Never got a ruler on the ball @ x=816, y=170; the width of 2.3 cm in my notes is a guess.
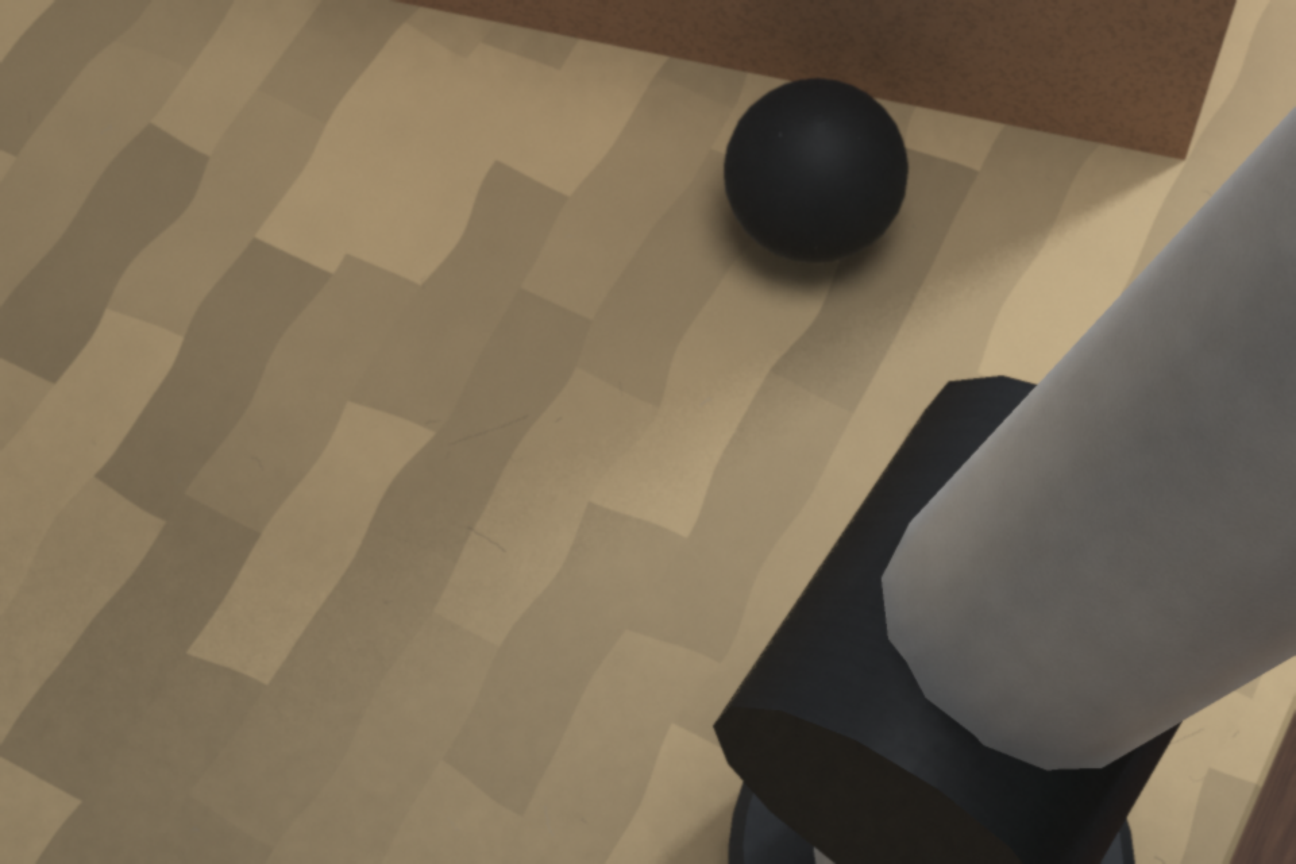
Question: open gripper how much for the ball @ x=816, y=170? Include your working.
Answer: Depth ≈ 73.6 cm
Opposite edges: (724, 171), (907, 171)
Apparent size = 907 - 724 = 183 px
Focal length ≈ 2400 px
Actual size = depth * apparent size / focal length = 73.6 * 183 / 2400 = 5.6 cm
